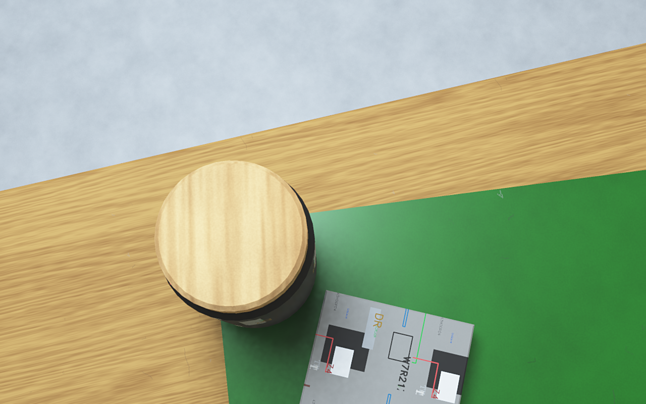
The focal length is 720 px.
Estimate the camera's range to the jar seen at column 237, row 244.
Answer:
11.1 inches.
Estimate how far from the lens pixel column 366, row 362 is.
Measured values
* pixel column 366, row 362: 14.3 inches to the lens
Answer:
14.3 inches.
